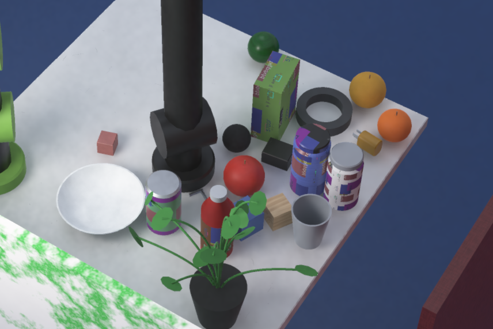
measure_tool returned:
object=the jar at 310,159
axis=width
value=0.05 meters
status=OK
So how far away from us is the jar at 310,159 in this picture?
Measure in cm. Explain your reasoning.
Physical span = 5.0 cm (given)
Endpoints: (292, 158), (327, 161)
Span in pixels = sqrt((327 - 292)^2 + (161 - 158)^2) = 35 px
Focal length ≈ 1300 px
Depth = focal length * physical span / span in pixels = 1300 * 5.0 / 35 = 185.7 cm
